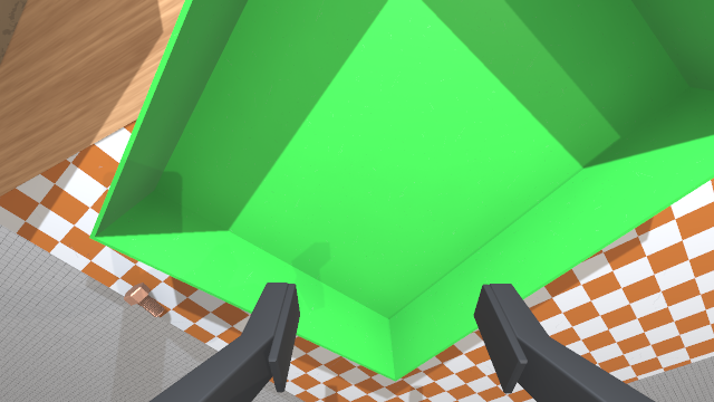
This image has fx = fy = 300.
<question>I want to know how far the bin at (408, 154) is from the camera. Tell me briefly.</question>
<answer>Around 19.4 centimetres.</answer>
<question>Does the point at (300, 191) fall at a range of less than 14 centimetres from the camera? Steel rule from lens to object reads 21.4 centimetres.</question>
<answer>No.</answer>
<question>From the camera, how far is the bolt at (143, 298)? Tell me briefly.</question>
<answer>The depth is 26.1 centimetres.</answer>
